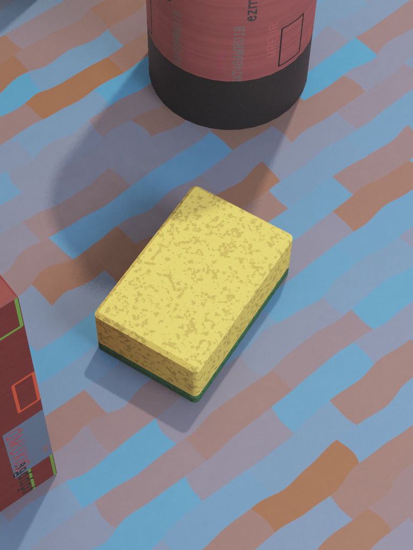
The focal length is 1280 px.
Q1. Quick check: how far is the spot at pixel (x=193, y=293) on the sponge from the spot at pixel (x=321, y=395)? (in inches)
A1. Close to 3.1 in.

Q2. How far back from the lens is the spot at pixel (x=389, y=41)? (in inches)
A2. Roughly 28.3 in.

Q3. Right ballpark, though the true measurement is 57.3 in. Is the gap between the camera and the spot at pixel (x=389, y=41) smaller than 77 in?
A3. yes

